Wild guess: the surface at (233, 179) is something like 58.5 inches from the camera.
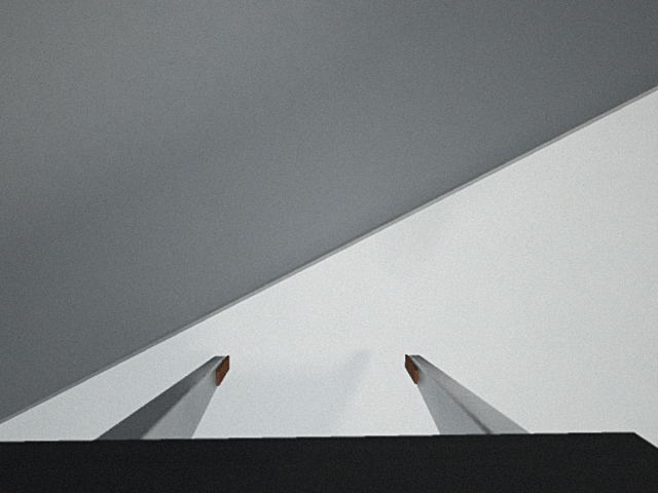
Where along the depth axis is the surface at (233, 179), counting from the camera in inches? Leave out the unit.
37.8

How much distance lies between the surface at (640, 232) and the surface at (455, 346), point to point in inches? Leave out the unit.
4.7

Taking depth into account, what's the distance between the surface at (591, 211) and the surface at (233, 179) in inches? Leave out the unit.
36.9

